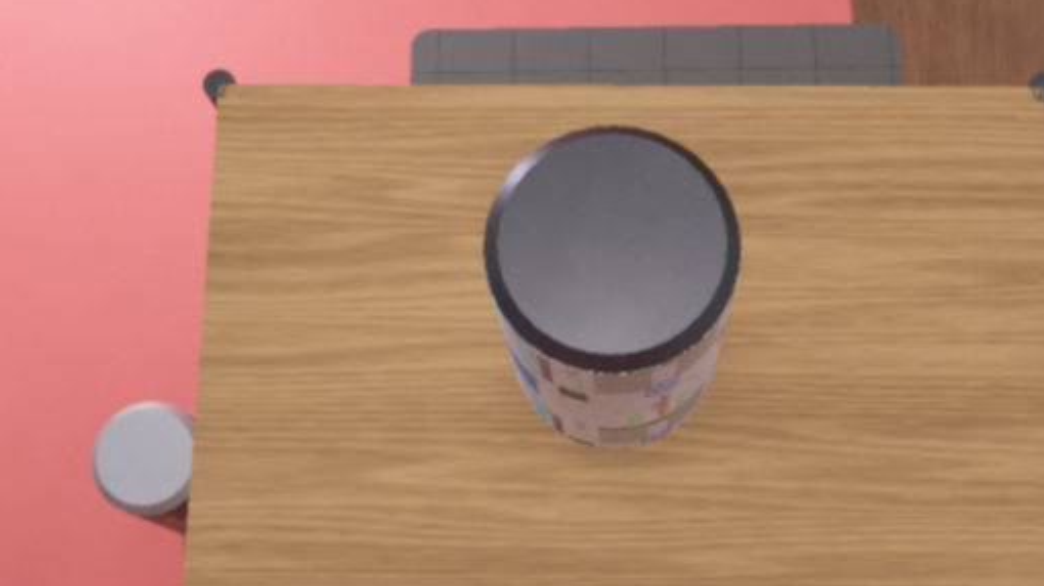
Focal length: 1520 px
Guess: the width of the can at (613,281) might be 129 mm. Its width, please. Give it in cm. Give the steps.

Depth: about 38.3 cm
Edges: (490, 286), (733, 286)
Size in the image = 733 - 490 = 243 px
Physical size = depth * size in the image / focal length = 38.3 * 243 / 1520 = 6.1 cm
